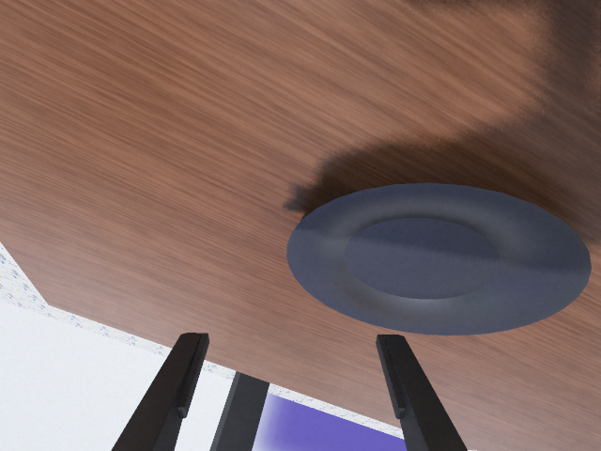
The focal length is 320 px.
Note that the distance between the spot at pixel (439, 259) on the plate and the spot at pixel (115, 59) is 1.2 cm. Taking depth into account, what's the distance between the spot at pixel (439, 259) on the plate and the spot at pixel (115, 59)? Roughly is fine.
About 17 cm, going by the photo. Is 1.2 cm a typo?
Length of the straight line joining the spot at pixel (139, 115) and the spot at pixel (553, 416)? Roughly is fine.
about 47 cm
